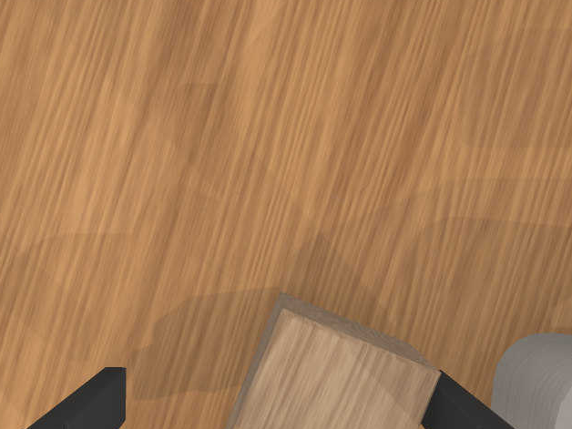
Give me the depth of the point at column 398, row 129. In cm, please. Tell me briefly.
It's roughly 14.9 cm from the lens.
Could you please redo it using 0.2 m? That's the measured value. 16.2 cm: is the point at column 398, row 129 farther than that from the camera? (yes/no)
yes
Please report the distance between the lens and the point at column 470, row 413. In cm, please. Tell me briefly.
That's 14 cm.
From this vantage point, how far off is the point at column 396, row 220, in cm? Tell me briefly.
The camera is 20 cm from the point at column 396, row 220.
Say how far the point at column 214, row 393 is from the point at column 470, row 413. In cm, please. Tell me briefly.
Straight line: 12.4 cm.
